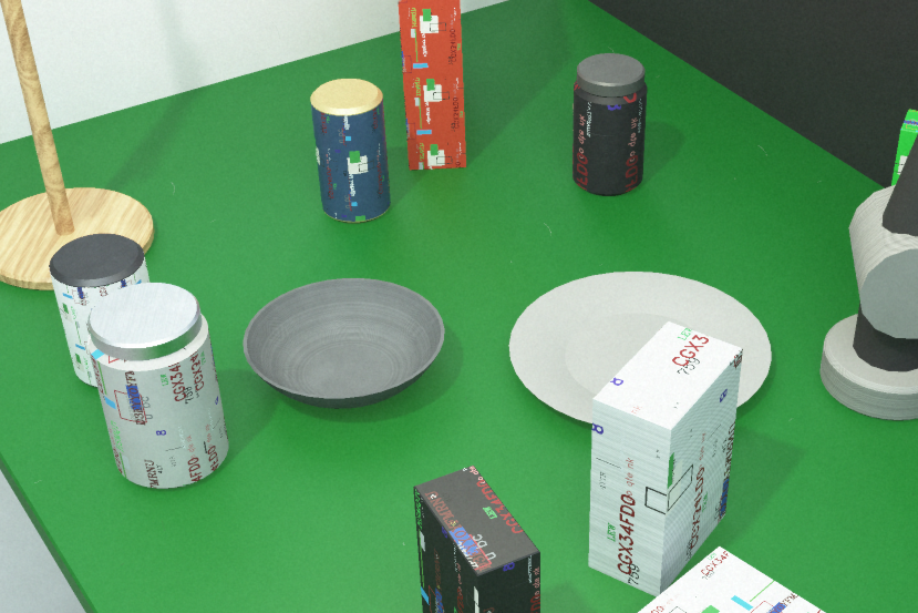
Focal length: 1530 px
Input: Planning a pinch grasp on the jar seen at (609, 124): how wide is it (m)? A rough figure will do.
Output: 0.07 metres or so.
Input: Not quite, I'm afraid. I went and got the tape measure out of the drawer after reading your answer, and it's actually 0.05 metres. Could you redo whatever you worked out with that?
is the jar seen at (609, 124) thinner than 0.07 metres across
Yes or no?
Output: yes
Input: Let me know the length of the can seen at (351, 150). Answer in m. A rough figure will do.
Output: 0.1 metres.
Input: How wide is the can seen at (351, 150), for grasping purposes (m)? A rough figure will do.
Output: 0.05 metres wide.
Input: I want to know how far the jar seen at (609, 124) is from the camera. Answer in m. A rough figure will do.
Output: It's 1.05 metres away.
